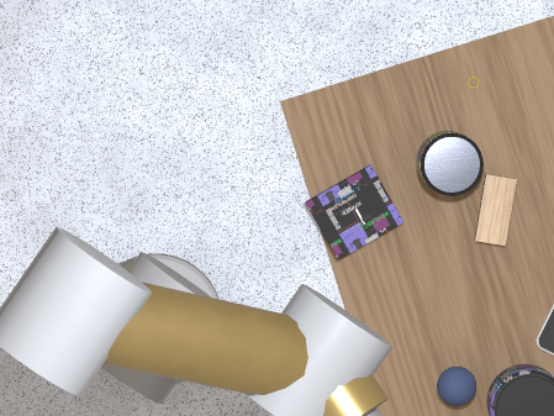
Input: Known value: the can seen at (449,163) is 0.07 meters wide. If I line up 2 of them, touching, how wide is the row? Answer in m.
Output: 0.14 meters
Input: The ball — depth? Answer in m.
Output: approx. 3.76 meters
